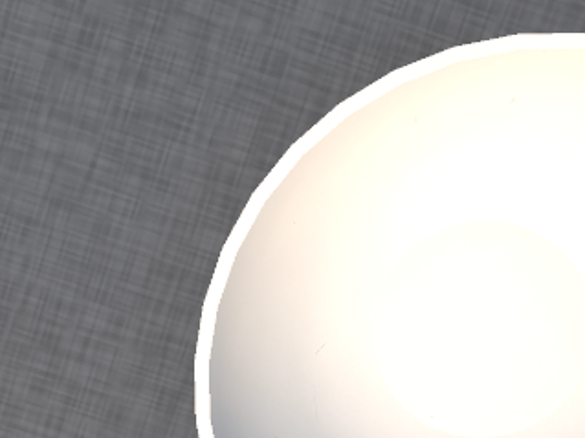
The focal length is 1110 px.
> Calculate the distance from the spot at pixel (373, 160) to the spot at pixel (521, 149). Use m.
Around 0.037 meters, point to point.
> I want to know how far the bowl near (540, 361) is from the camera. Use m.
0.289 meters from the camera.
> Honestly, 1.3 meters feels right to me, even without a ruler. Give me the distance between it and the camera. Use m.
0.289 meters.
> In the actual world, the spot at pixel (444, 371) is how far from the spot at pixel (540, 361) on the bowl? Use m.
Estimated: 0.024 meters.
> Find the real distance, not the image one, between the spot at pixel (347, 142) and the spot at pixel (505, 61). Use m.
~0.038 meters
